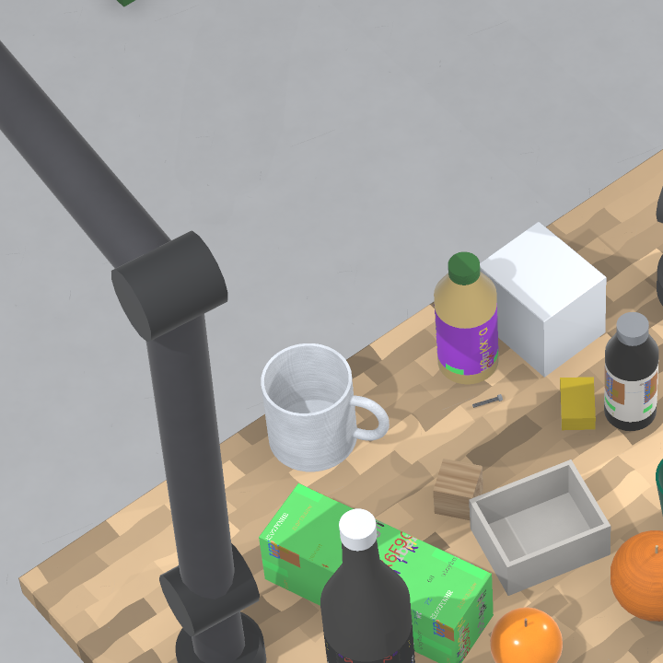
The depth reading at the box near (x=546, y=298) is 2.8 meters.
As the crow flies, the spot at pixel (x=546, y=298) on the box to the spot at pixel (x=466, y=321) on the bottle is 0.08 meters.
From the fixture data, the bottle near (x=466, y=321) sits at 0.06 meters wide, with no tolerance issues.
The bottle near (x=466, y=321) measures 0.06 meters across.
